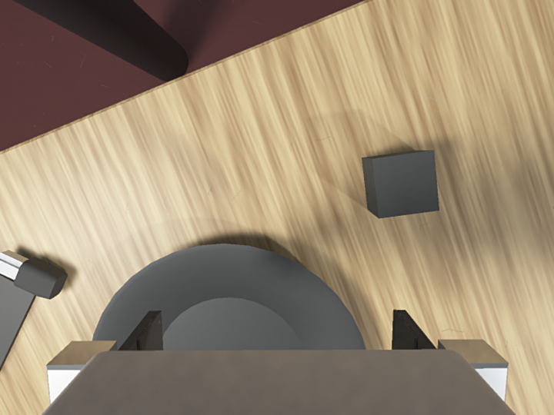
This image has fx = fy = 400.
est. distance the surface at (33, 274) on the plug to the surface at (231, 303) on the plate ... 11.3 cm
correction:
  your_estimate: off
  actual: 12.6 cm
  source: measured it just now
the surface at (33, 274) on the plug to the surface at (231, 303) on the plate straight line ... 12.6 cm
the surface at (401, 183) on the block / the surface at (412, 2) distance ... 11 cm
